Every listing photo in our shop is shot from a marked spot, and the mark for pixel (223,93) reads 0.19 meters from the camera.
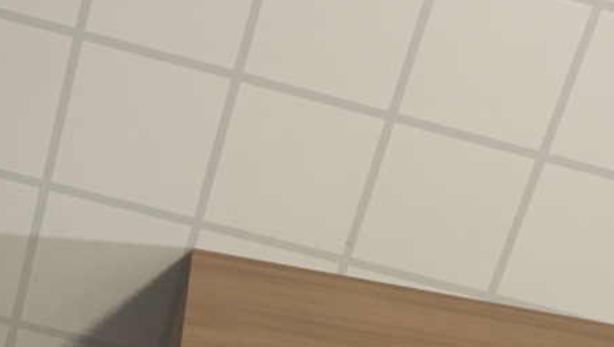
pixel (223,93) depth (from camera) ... 0.19 meters
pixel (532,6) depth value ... 0.19 meters
